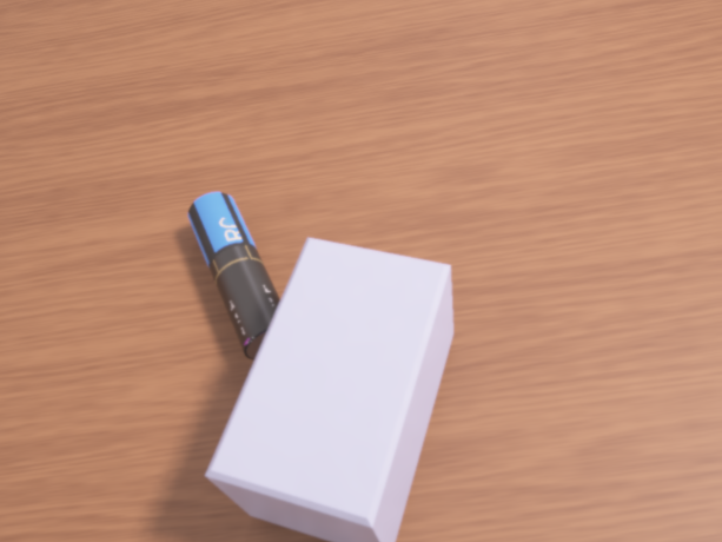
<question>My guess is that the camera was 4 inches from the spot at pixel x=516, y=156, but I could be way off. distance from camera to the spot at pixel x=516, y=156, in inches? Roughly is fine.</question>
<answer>11</answer>
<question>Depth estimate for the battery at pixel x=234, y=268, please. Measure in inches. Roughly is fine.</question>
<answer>9</answer>
